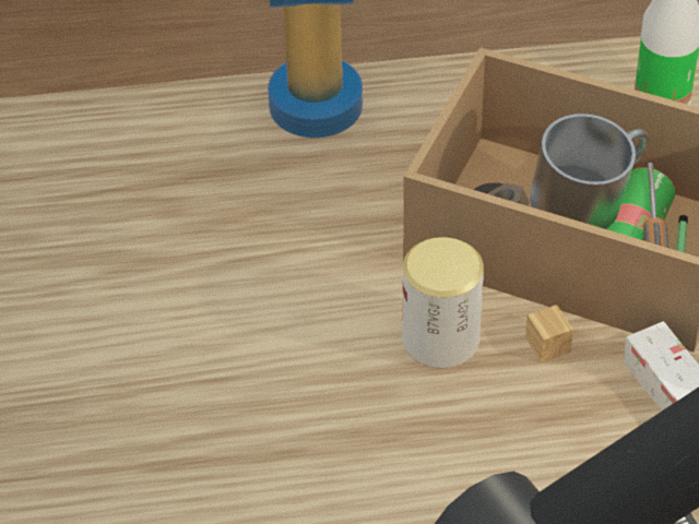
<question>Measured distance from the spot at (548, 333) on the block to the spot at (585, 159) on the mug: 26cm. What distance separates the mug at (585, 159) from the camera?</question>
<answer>243cm</answer>
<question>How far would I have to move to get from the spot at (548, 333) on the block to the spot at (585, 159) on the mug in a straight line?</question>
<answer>26cm</answer>
